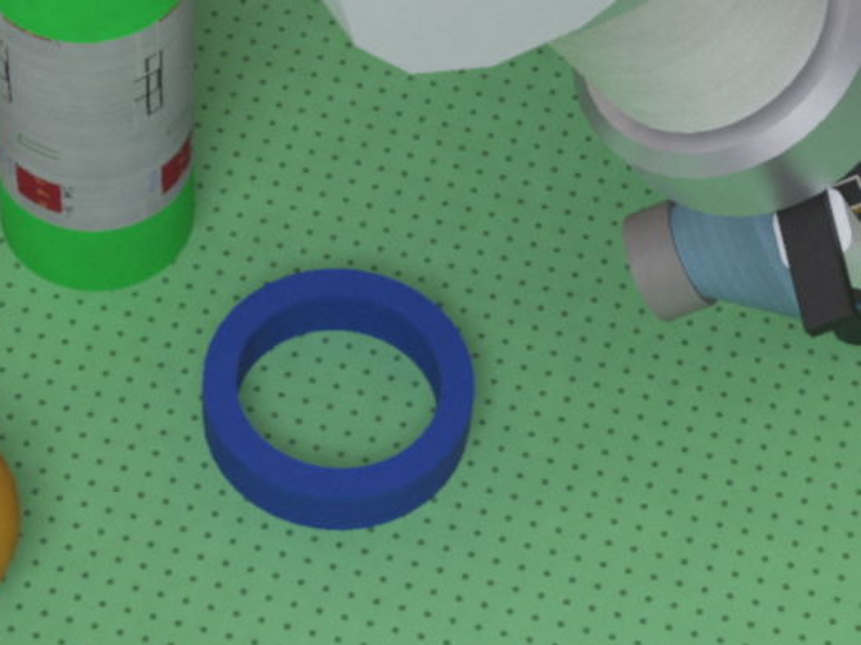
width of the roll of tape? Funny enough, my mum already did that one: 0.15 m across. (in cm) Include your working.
Real size: about 15.0 cm, as given
Answer: 15.0 cm
